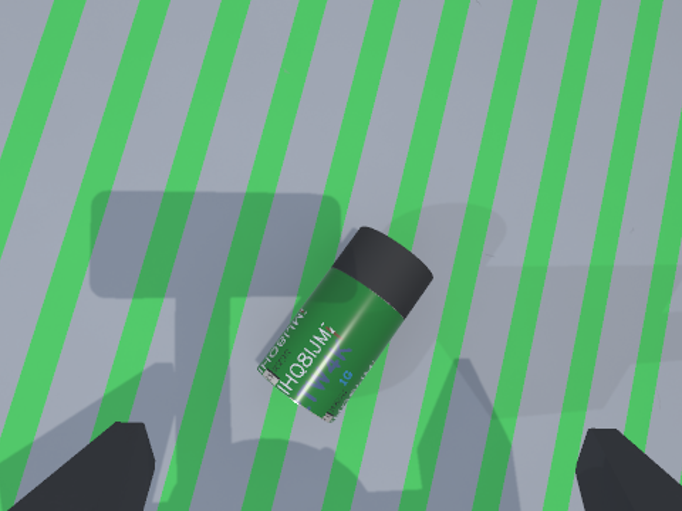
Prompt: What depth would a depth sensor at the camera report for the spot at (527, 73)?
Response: 19.4 cm.

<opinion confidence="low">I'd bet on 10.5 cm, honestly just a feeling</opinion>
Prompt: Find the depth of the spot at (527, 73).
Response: 19.4 cm.

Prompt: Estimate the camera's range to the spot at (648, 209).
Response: 19.5 cm.

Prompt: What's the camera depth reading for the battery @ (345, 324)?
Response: 15.3 cm.

